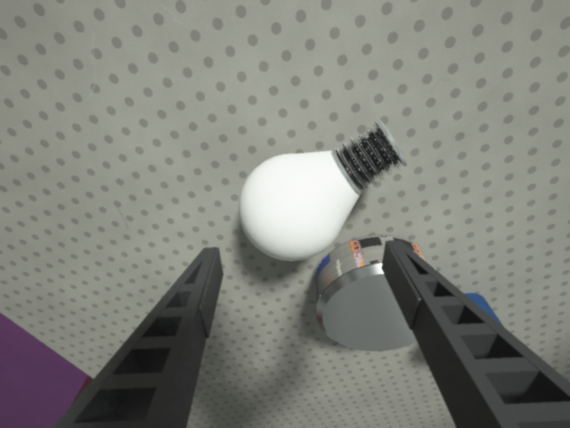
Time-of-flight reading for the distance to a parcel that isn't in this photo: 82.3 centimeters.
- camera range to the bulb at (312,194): 13.1 centimeters.
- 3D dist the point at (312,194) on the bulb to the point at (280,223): 1.9 centimeters.
